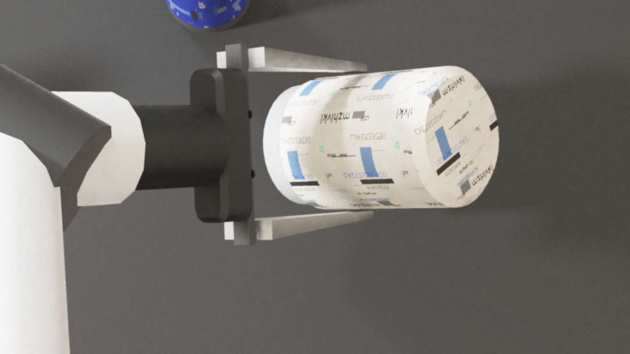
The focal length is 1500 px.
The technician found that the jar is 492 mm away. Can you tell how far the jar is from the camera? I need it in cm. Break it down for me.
Depth ≈ 49.2 cm, as given
So the depth is 49.2 cm.
